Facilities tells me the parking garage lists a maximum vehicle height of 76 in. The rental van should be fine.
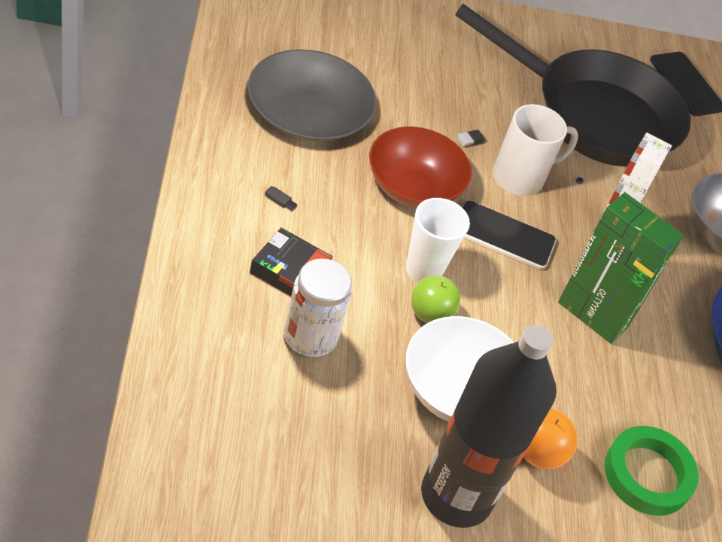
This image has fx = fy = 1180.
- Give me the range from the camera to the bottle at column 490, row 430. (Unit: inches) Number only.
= 47.1
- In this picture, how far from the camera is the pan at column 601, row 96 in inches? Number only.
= 74.2
